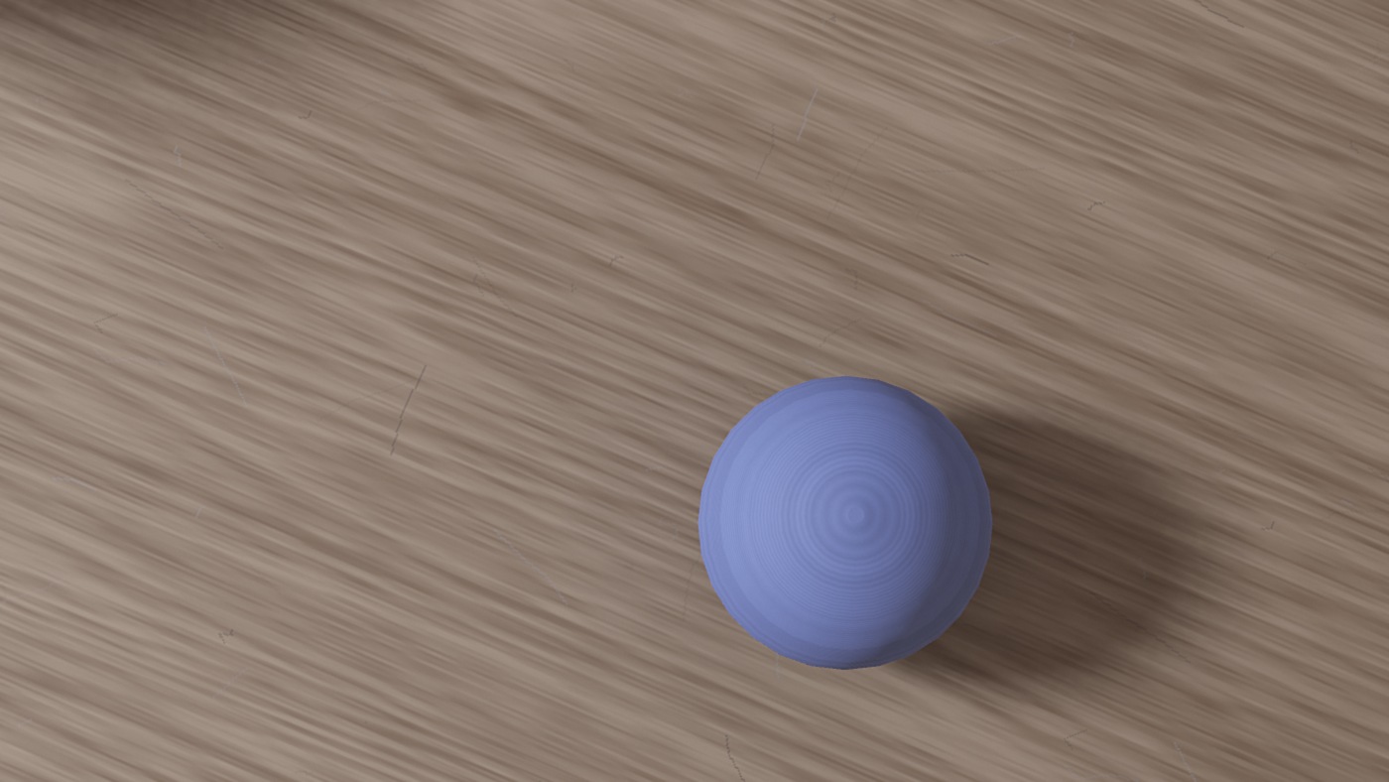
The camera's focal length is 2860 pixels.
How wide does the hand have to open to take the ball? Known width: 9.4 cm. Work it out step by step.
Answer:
Actual span = 9.4 cm (your figure)
There's nothing to calculate: the width is 9.4 cm.
